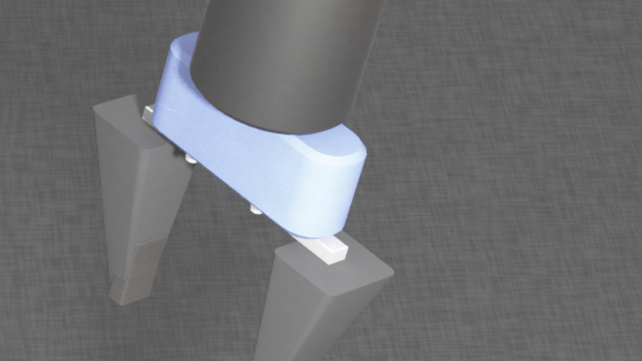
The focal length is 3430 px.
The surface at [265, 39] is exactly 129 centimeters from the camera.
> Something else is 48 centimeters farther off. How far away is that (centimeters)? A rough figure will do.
177 centimeters
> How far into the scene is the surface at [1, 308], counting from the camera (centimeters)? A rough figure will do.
186 centimeters
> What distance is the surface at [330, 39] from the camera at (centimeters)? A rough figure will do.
129 centimeters
